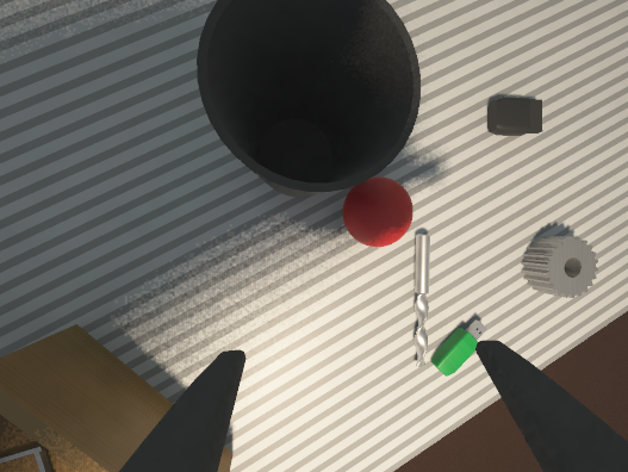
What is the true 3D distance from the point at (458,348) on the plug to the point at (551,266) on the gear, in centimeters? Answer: About 8.5 cm.
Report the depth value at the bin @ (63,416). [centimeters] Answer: About 13.8 cm.
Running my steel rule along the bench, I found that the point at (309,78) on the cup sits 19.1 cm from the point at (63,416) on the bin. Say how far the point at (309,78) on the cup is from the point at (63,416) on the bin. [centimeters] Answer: 19.1 cm.
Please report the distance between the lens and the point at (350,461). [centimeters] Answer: About 20.9 cm.
